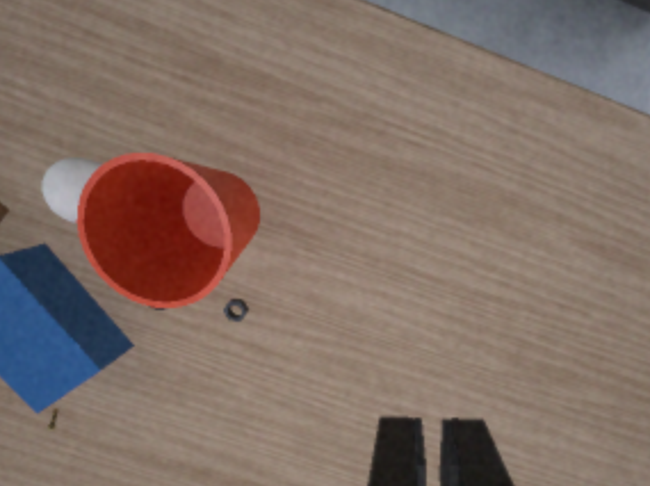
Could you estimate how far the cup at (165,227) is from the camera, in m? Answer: 0.277
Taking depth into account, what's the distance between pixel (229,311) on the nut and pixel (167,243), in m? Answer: 0.058
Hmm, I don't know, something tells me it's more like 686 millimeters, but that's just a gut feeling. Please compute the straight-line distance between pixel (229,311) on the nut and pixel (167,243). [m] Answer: 0.058
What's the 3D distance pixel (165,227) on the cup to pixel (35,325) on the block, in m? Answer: 0.096
